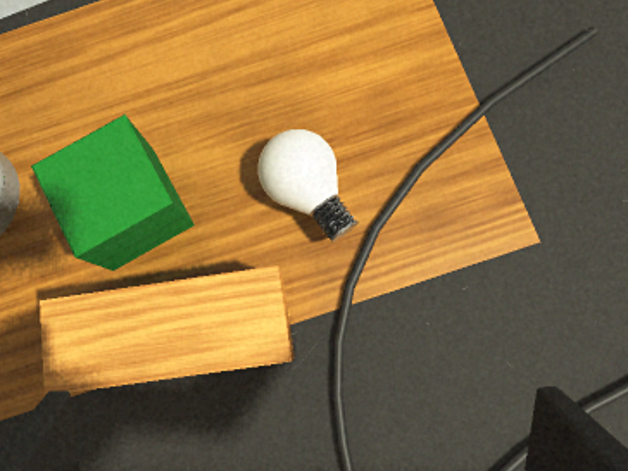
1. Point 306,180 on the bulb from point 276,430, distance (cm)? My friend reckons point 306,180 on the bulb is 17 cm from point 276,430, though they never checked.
12 cm
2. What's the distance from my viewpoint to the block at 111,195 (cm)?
22 cm
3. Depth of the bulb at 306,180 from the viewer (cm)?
24 cm
